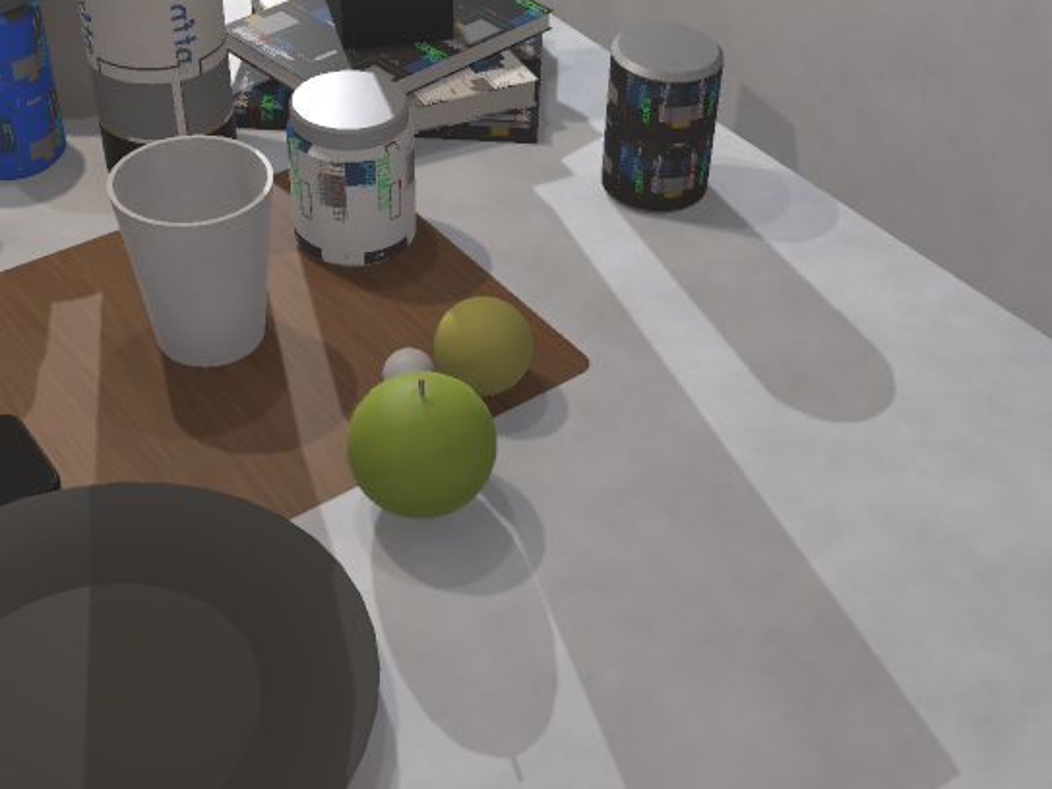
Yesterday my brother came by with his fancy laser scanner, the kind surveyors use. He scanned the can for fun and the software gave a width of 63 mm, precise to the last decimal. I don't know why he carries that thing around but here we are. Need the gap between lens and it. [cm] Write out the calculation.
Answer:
Real size = 6.3 cm (your figure)
Endpoints: (608, 113), (716, 122)
Size in pixels = sqrt((716 - 608)^2 + (122 - 113)^2) = 108 px
Focal length: about 1490 px
Depth = focal length * real size / size in pixels = 1490 * 6.3 / 108 = 86.9 cm
